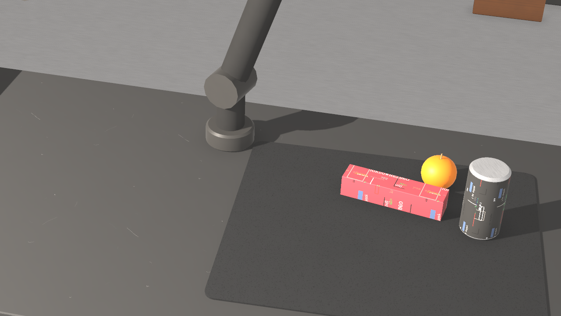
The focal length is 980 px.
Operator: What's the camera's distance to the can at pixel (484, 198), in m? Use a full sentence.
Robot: The can at pixel (484, 198) sits 1.54 metres from the camera.
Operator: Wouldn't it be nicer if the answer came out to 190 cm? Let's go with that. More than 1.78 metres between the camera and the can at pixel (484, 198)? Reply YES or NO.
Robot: NO
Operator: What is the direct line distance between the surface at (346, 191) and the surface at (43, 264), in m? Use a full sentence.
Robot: The distance from the surface at (346, 191) to the surface at (43, 264) is 0.52 metres.
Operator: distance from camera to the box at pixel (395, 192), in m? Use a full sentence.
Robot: Relative to the camera, the box at pixel (395, 192) sits at a depth of 1.64 metres.
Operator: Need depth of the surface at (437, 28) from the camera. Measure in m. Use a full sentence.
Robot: Seen from the camera, the surface at (437, 28) lies at a depth of 4.07 metres.
